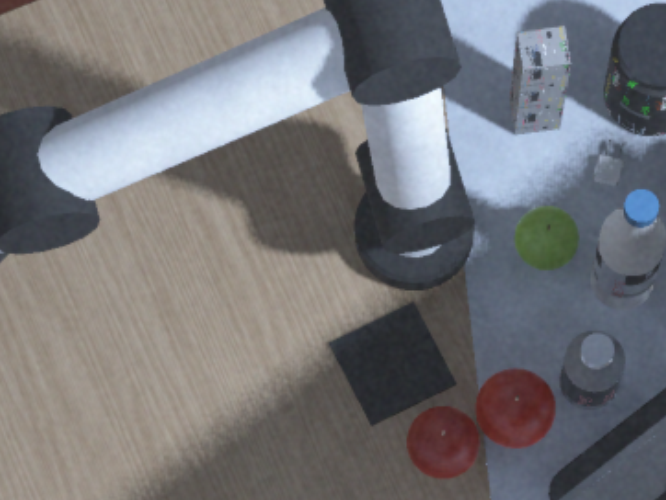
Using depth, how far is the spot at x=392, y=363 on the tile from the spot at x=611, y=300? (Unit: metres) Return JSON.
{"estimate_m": 0.2}
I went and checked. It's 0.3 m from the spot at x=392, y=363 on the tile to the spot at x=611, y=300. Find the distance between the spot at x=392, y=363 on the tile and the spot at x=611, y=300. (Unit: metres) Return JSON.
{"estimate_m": 0.3}
